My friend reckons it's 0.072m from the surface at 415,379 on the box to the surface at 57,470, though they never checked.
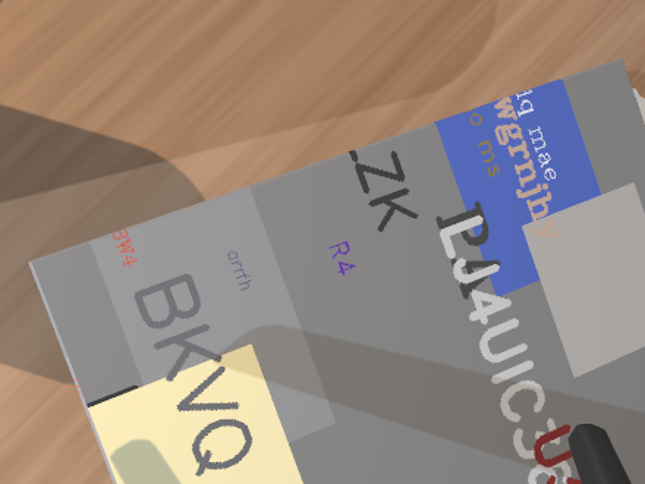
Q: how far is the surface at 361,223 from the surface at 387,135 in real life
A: approx. 0.096m
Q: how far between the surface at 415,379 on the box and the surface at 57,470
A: approx. 0.128m
